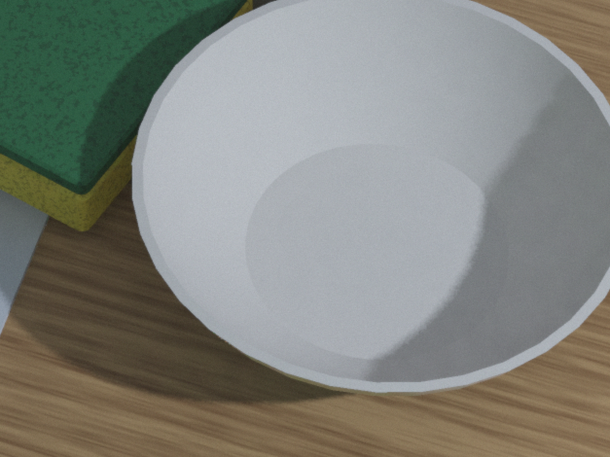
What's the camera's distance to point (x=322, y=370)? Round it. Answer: about 33 inches
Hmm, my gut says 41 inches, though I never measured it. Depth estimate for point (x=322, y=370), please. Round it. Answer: about 33 inches
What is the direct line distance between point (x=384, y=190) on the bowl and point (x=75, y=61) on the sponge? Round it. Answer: about 4 inches
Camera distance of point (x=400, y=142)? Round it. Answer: about 35 inches
